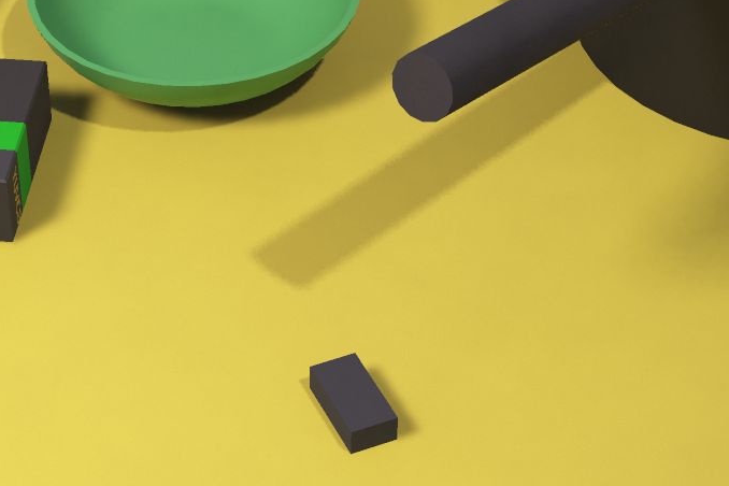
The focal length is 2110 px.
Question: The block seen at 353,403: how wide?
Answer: About 1.8 centimeters

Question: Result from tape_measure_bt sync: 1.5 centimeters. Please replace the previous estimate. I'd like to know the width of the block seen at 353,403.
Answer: 1.5 centimeters

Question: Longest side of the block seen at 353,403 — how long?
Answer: About 2.7 centimeters

